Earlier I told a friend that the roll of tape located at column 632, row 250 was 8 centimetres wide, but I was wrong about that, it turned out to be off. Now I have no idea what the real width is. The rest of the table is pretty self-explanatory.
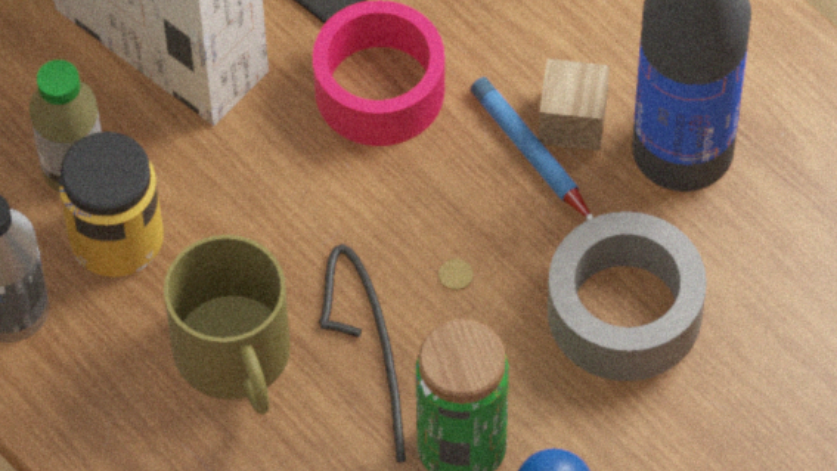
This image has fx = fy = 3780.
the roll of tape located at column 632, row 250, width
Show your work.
Depth ≈ 268.7 cm
Opposite edges: (548, 290), (704, 303)
Apparent size = √((704 − 548)² + (303 − 290)²) = 157 px
Real size = depth × apparent size / focal length = 268.7 × 157 / 3780 = 11.2 cm
